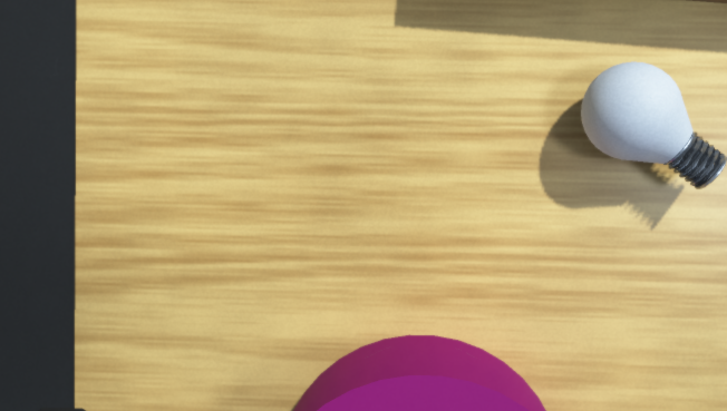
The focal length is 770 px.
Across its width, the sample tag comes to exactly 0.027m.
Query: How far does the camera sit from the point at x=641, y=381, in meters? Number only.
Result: 0.26
